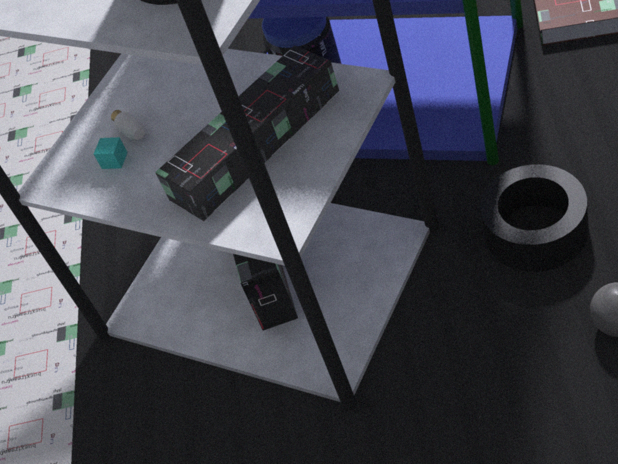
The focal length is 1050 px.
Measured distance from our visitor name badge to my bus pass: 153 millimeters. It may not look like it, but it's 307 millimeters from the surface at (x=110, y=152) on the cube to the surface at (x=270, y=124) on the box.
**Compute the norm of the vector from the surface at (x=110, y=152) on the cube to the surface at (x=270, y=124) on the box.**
307 millimeters

